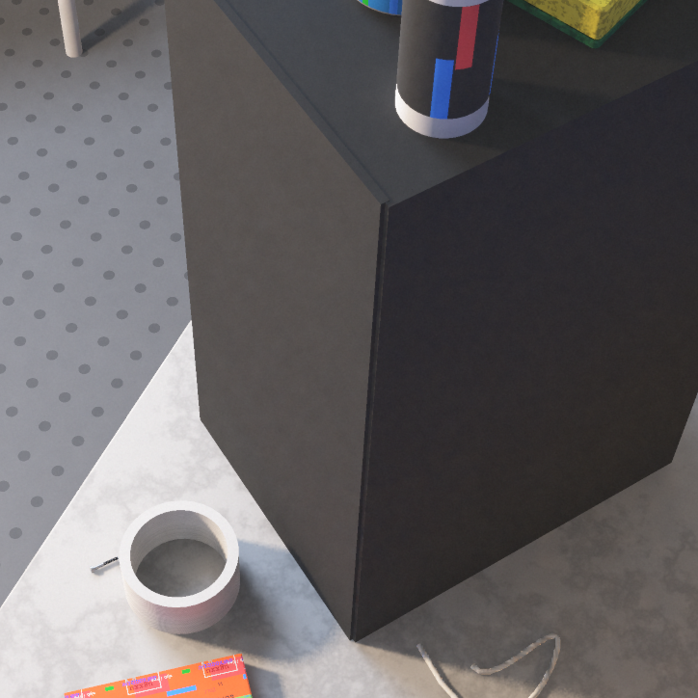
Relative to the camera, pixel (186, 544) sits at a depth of 4 ft.
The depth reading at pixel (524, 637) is 4 ft.
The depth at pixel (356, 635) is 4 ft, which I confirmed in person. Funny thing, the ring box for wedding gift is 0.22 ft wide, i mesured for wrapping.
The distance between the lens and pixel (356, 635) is 4 ft.
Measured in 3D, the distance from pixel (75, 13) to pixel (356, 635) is 5 ft.
